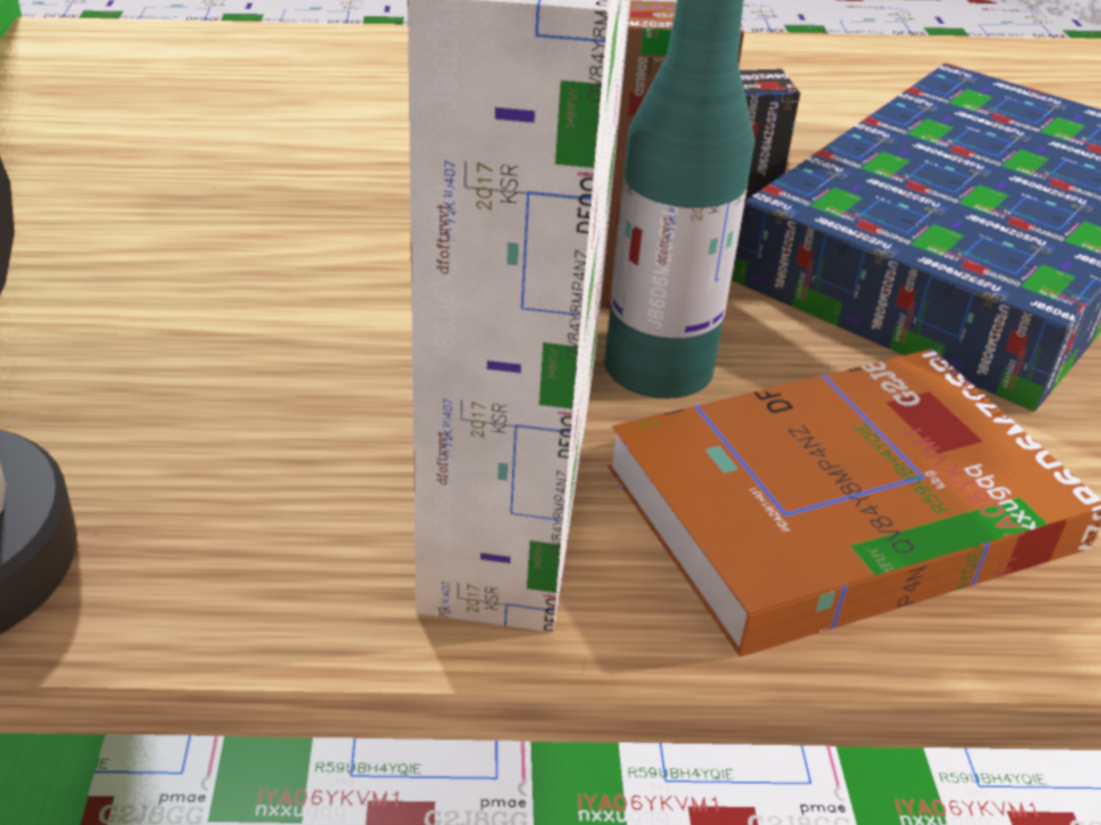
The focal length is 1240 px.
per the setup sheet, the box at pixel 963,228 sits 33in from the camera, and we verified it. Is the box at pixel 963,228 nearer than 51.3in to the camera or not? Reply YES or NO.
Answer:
YES.
